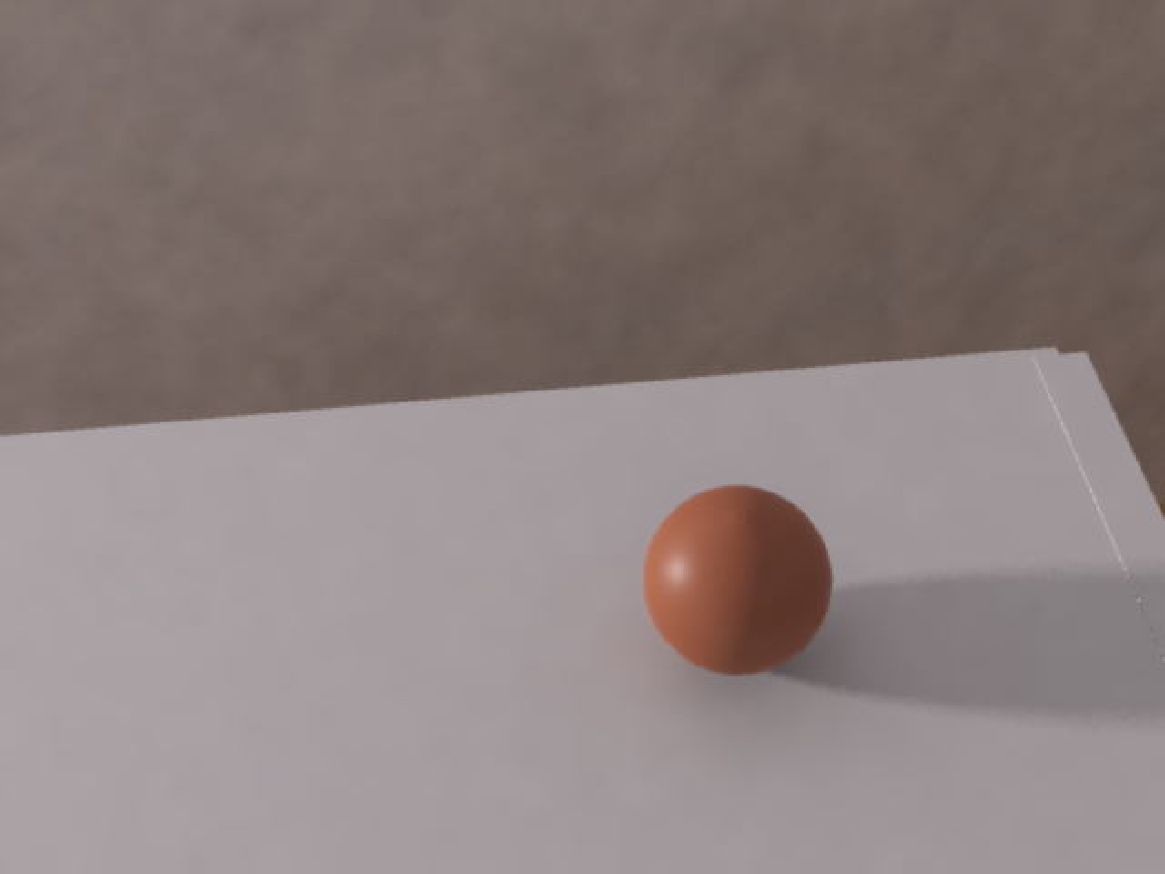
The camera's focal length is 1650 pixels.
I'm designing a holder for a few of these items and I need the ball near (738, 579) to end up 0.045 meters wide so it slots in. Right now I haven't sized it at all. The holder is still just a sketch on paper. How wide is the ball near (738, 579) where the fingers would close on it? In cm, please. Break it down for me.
Distance from the camera ≈ 36.3 cm
Edges: (671, 513), (804, 646)
Size in pixels = √((804 - 671)² + (646 - 513)²) = 188 px
Physical size = distance from the camera · size in pixels / focal length = 36.3 · 188 / 1650 = 4.1 cm
